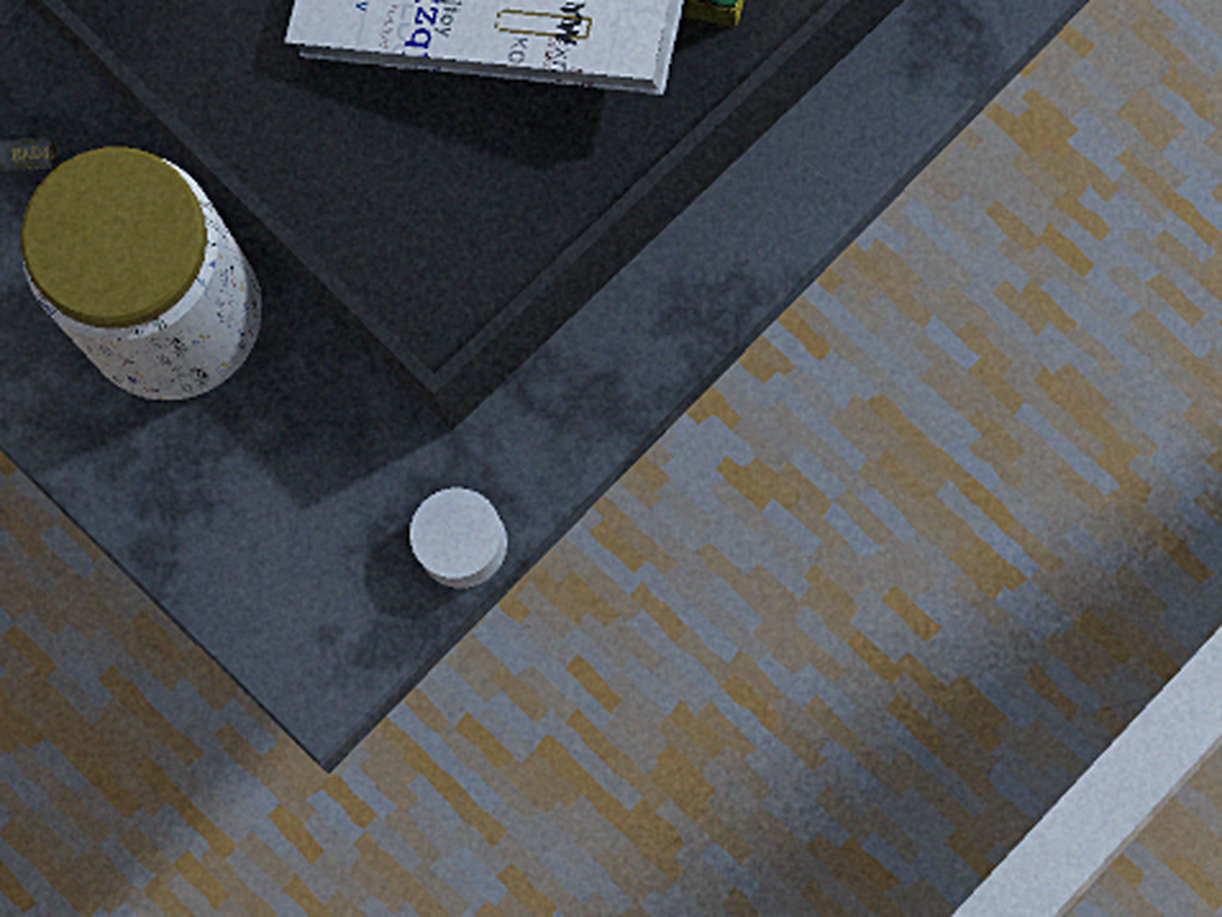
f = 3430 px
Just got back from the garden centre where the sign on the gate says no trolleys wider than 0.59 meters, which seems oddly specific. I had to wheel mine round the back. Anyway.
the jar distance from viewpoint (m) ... 1.43
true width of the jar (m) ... 0.08
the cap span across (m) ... 0.04
